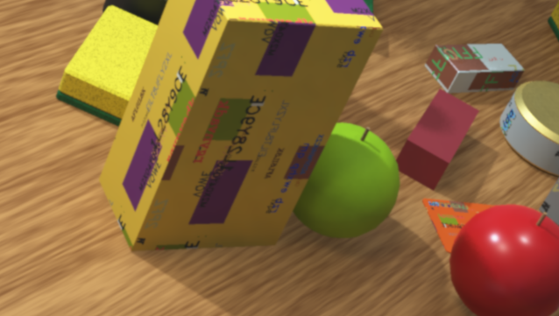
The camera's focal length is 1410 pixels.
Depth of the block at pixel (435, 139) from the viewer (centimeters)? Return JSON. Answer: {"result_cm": 101.3}
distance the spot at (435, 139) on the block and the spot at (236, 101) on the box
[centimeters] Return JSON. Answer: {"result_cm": 26.1}
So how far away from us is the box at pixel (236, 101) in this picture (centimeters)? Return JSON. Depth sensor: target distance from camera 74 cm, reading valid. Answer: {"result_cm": 74}
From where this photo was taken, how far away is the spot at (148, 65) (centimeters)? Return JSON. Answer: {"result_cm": 77.2}
